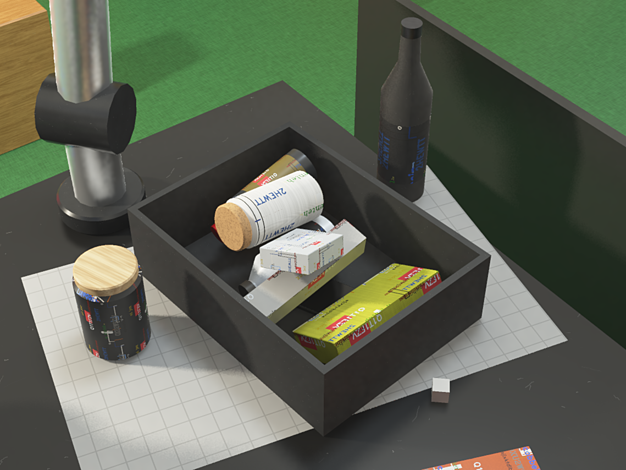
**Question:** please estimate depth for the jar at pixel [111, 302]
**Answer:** about 1.33 m

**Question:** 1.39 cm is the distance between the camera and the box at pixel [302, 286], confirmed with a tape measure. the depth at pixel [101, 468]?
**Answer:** about 1.29 m

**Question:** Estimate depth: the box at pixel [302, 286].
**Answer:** That 1.39 cm doesn't fit this picture. I'd estimate 1.39 m.

